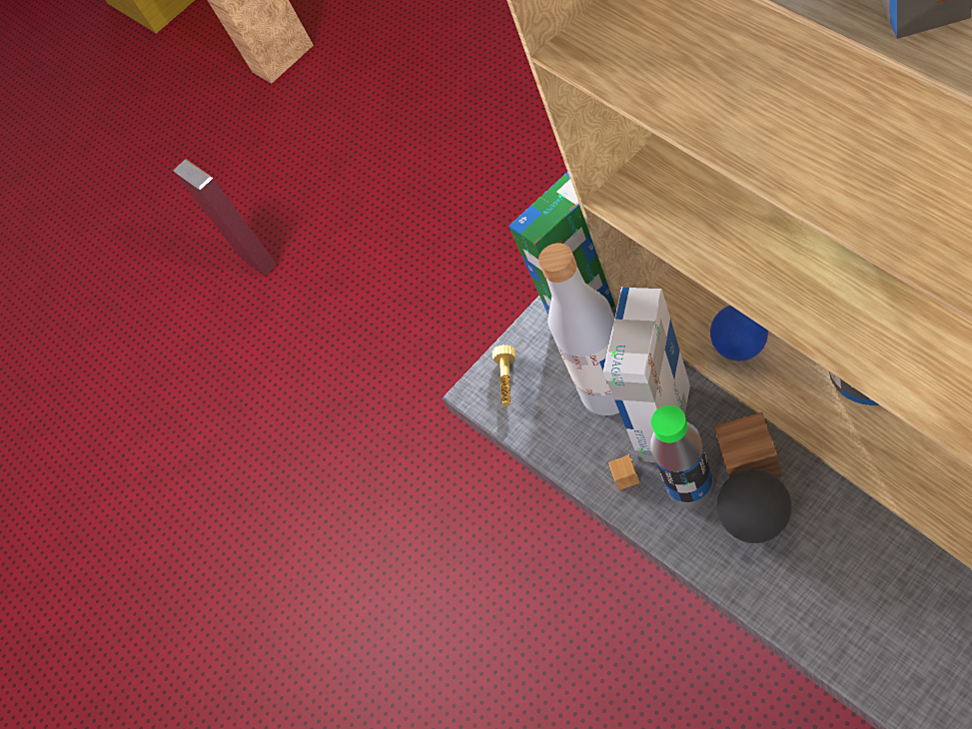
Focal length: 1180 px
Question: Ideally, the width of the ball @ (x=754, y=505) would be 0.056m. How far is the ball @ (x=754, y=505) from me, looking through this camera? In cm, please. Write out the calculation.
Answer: Actual size ≈ 6.5 cm
Endpoints: (720, 489), (787, 522)
Size in the image = sqrt((787 - 720)^2 + (522 - 489)^2) = 75 px
Depth = focal length * actual size / size in the image = 1180 * 6.5 / 75 = 102.3 cm
